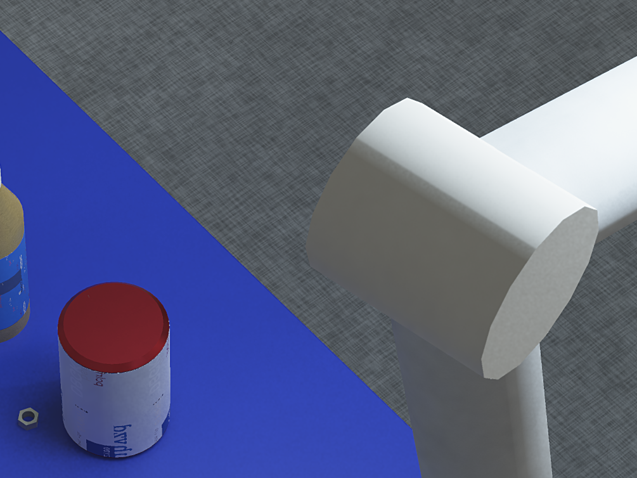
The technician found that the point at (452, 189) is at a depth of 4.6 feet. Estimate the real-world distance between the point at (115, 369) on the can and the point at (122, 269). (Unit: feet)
0.6

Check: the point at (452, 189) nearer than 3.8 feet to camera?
no

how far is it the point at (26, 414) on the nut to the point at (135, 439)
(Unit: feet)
0.3

